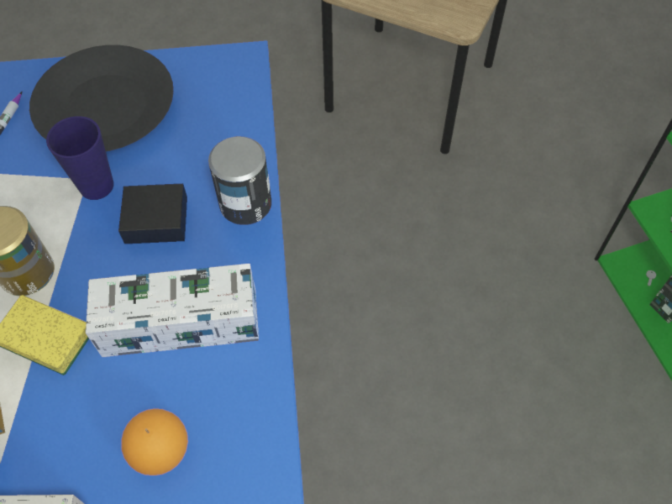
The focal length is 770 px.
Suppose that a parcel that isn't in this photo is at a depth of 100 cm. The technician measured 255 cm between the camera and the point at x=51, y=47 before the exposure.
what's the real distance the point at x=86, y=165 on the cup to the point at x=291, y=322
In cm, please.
Straight line: 106 cm.
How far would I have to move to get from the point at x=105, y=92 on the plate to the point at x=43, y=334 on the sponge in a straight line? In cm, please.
I get 43 cm.
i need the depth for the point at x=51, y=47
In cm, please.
Depth: 255 cm.
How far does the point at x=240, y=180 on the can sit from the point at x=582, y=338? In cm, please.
Straight line: 130 cm.
